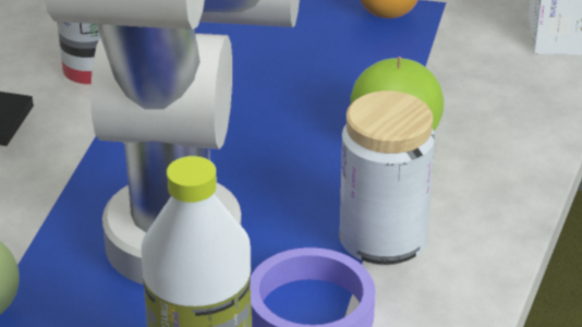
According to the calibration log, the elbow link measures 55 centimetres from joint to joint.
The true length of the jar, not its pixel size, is 13.2 centimetres.
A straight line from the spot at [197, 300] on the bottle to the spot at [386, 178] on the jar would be 21.5 centimetres long.
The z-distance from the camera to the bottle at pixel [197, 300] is 90.1 centimetres.
